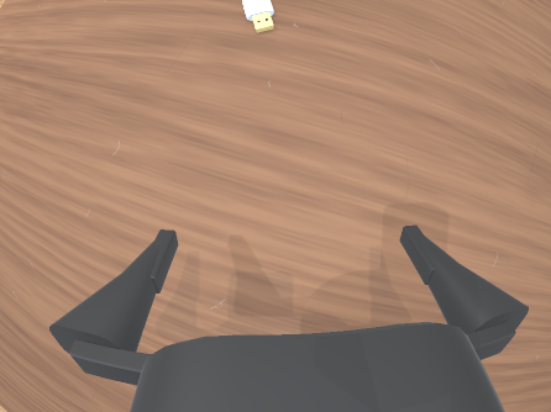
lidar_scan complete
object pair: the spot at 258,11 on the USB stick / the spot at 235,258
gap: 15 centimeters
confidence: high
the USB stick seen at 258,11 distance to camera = 15.4 centimeters.
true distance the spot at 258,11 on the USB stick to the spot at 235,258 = 15 centimeters.
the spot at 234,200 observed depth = 16.3 centimeters.
